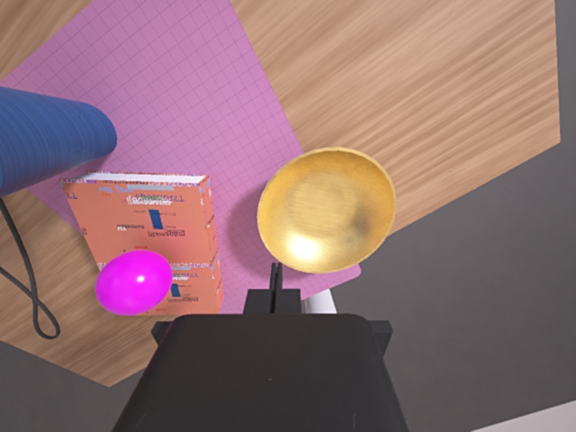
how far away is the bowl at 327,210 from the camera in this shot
26.4 centimetres.
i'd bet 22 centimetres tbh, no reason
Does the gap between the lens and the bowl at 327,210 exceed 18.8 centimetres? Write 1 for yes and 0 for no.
1
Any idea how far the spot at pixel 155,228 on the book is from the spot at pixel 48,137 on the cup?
11.3 centimetres.
